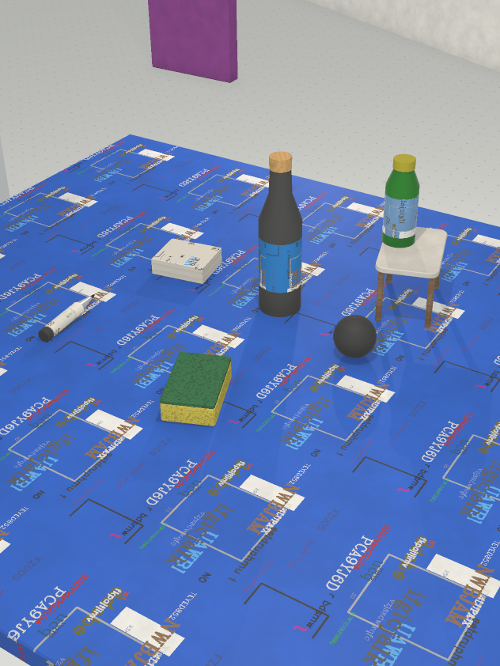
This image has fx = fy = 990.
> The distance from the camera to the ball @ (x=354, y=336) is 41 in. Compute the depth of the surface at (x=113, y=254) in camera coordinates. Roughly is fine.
about 50 in
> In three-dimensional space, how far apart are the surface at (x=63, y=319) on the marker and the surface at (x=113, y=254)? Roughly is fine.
about 7 in
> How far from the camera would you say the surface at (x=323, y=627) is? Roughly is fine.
about 30 in
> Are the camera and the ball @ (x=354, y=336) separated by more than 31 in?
yes
